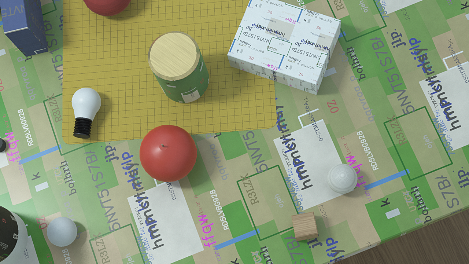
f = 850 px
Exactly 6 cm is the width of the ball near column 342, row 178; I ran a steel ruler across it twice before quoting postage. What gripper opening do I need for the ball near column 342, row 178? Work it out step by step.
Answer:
Real size ≈ 6.0 cm (given)
Answer: 6.0 cm
